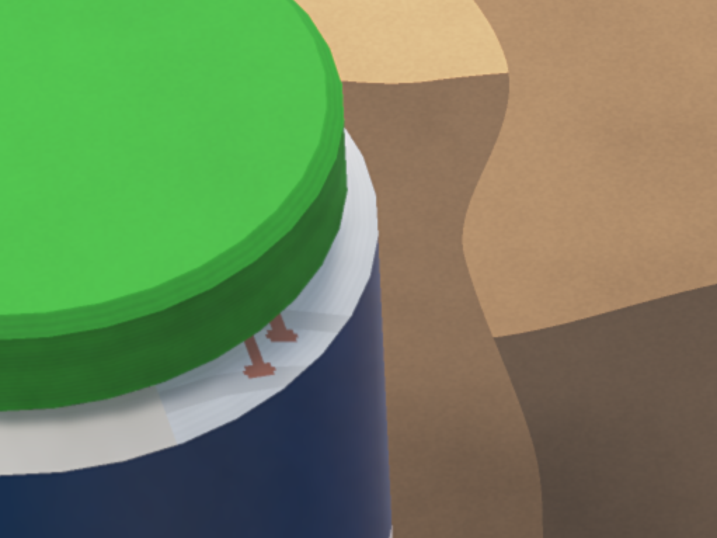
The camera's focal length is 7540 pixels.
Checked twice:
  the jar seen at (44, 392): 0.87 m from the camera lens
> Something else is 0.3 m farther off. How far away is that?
1.17 m
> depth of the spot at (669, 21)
1.086 m
